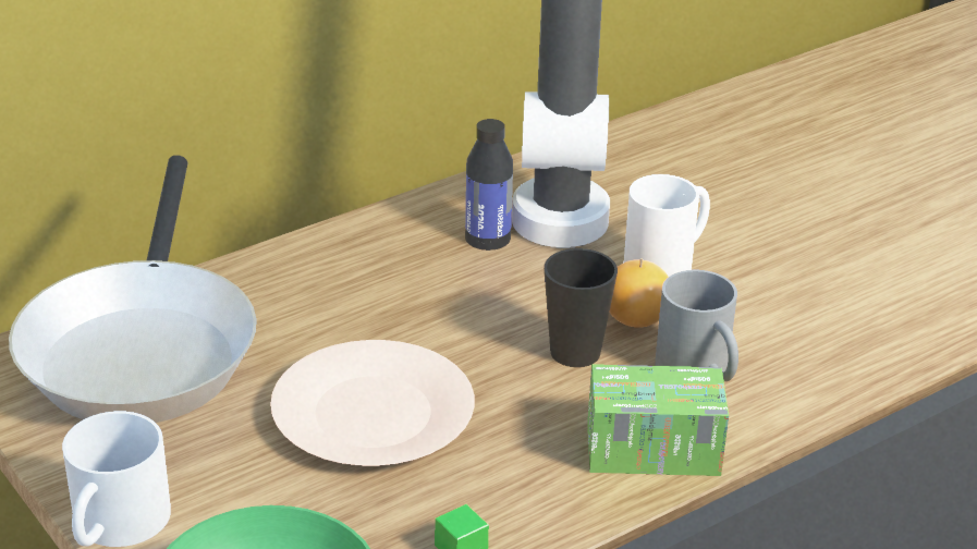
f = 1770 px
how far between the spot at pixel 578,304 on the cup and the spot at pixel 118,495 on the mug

roughly 48 cm

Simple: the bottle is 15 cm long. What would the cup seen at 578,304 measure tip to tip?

It's 12 cm long.

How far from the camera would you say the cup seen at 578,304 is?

The camera is 175 cm from the cup seen at 578,304.

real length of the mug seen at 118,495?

It's 12 cm long.

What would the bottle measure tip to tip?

I'll go with the given 15 cm.

